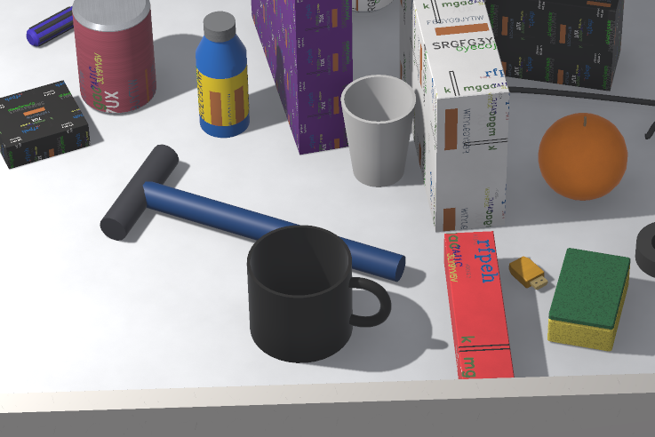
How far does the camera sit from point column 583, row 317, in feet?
The distance from the camera to point column 583, row 317 is 8 feet.
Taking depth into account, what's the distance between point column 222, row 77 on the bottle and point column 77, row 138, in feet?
The Euclidean distance from point column 222, row 77 on the bottle to point column 77, row 138 measures 0.5 feet.
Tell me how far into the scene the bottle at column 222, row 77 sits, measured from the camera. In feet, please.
Measured from the camera, the bottle at column 222, row 77 is 8.6 feet away.
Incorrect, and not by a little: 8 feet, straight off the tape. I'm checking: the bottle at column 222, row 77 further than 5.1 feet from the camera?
yes
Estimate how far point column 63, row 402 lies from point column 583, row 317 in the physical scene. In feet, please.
The vector from point column 583, row 317 to point column 63, row 402 has a length of 1.7 feet.
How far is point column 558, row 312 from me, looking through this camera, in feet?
The distance from the camera to point column 558, row 312 is 7.5 feet.
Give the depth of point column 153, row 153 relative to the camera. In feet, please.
The camera is separated from point column 153, row 153 by 8 feet.
